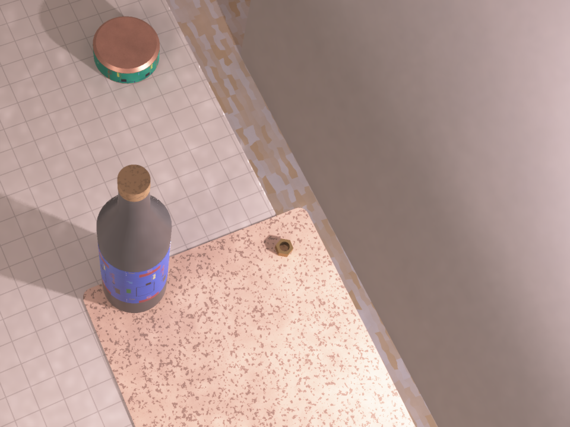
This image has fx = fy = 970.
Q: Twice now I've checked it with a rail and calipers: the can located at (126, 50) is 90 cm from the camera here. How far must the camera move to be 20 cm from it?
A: 70 cm
